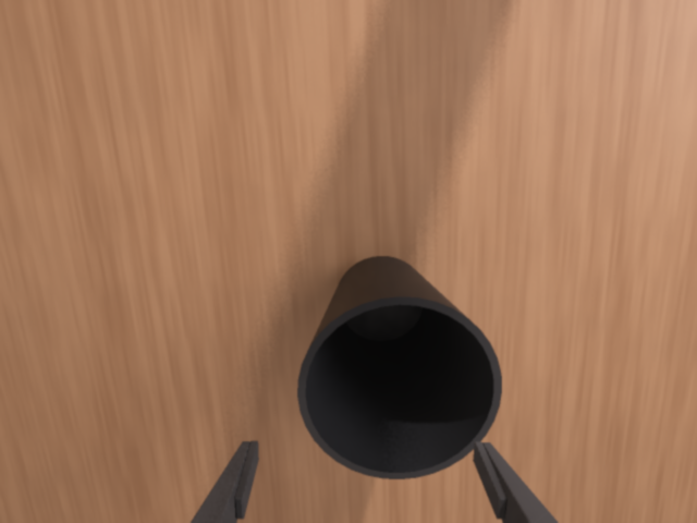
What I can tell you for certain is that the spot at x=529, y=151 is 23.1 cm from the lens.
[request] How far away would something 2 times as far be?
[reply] 46.2 cm
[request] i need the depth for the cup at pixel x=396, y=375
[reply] about 22.4 cm
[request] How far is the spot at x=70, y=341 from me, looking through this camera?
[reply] about 25.7 cm
